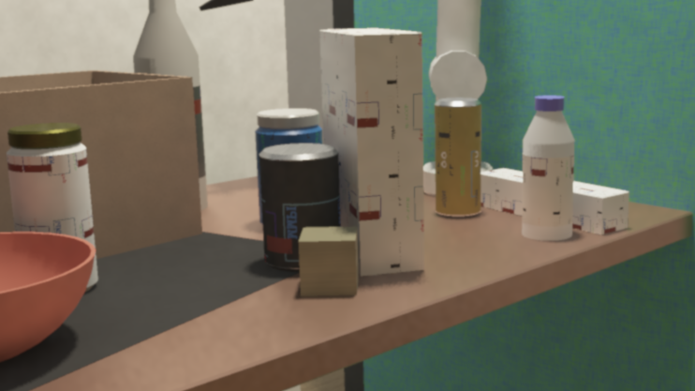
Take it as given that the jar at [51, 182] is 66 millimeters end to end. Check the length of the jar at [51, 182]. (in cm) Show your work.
Actual size ~ 6.6 cm (your figure)
There's nothing to calculate: the length is 6.6 cm.
